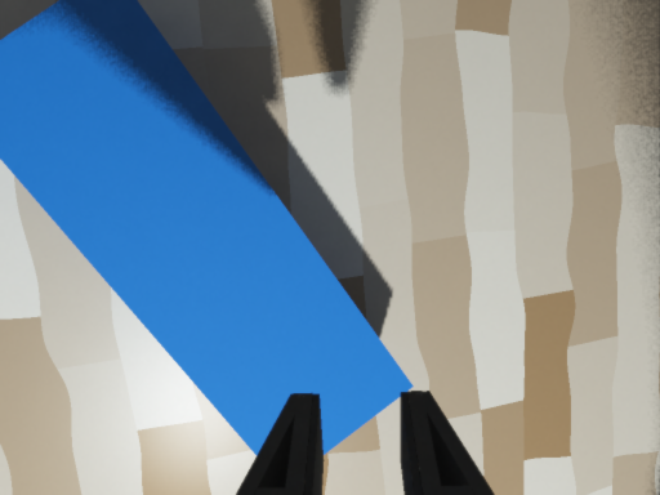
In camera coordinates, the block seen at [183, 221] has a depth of 18.5 cm.
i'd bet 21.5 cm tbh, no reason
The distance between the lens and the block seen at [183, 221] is 18.5 cm.
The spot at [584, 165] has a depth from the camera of 26.4 cm.
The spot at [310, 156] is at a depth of 23.6 cm.
